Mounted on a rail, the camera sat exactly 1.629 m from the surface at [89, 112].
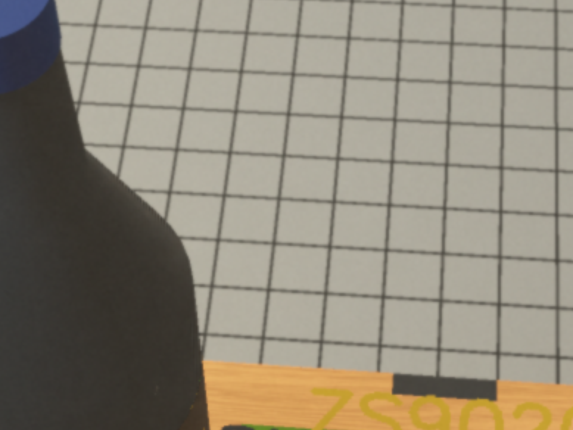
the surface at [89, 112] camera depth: 1.629 m
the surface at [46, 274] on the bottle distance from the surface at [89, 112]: 1.231 m
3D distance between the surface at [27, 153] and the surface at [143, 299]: 0.06 m
